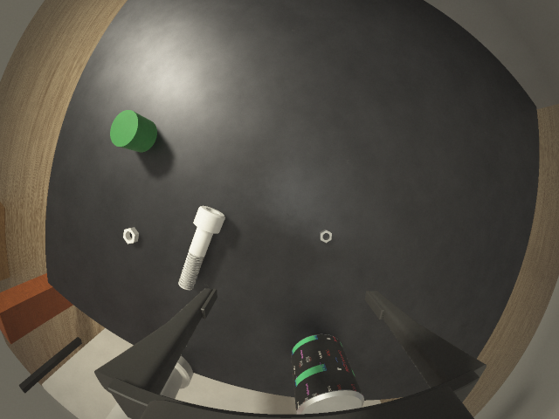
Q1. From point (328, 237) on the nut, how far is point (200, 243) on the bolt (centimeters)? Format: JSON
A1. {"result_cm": 14.3}

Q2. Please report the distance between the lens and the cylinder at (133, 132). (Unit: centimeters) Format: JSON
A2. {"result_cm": 19}

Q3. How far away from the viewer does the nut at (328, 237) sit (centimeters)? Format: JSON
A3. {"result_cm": 24.4}

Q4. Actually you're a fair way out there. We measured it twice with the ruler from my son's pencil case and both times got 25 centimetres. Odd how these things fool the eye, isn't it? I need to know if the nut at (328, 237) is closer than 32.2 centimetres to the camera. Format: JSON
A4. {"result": true}

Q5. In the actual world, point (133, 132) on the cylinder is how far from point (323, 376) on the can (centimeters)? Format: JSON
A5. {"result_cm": 34}

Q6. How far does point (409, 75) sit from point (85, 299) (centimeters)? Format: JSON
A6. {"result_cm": 65.4}

